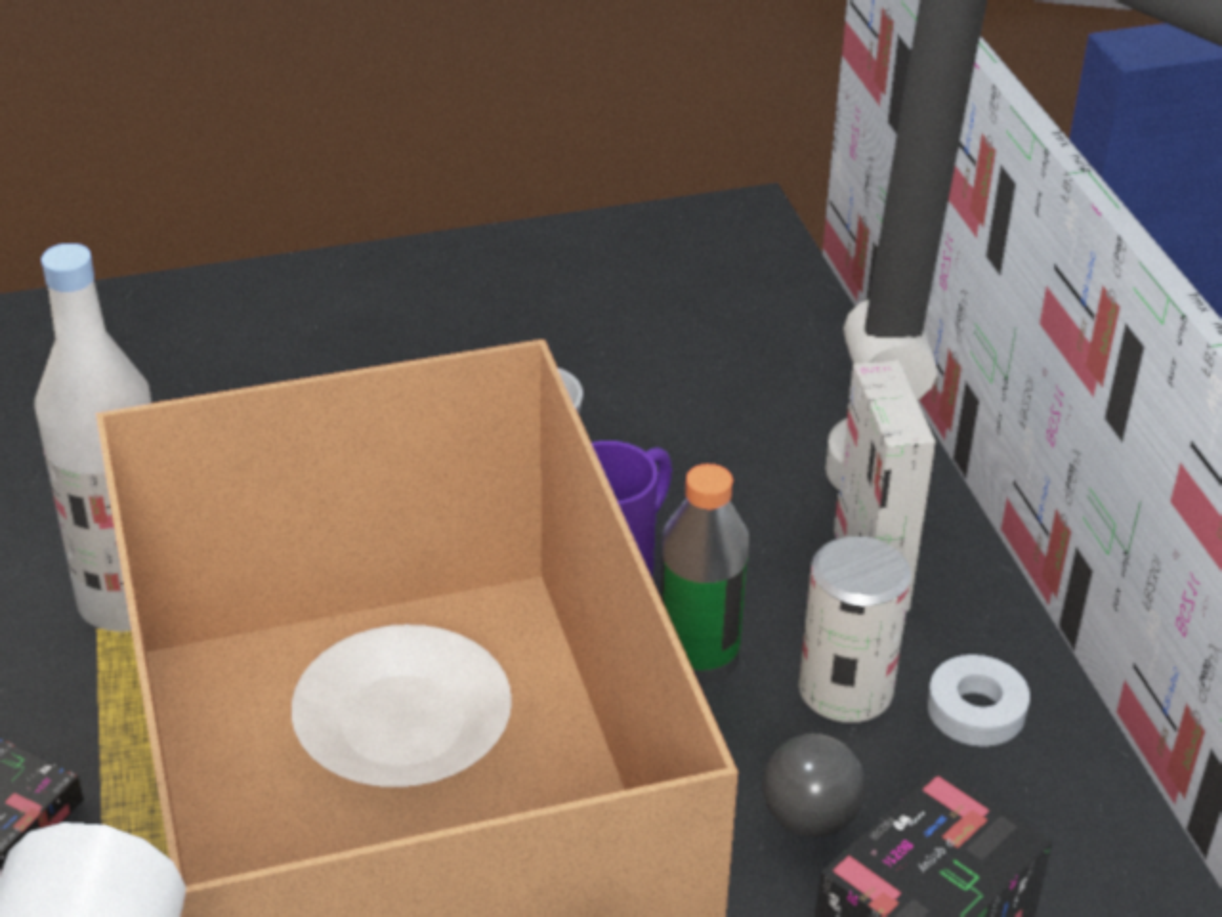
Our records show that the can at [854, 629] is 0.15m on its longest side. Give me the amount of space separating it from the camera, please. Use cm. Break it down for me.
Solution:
Physical size = 15.0 cm (as stated)
Opposite edges: (842, 721), (865, 537)
Apparent size = sqrt((865 - 842)^2 + (721 - 537)^2) = 185 px
Focal length ≈ 2060 px
Distance = focal length * physical size / apparent size = 2060 * 15.0 / 185 = 167.0 cm
